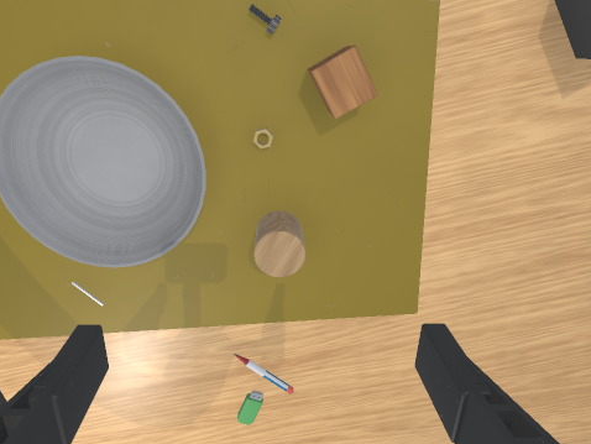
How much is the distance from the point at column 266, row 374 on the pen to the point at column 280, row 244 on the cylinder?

About 19.2 cm, straight-line.

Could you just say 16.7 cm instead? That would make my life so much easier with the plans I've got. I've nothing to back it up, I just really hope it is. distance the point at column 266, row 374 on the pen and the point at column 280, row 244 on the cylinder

Estimated: 19.2 cm.

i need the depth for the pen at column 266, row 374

47.1 cm or so.

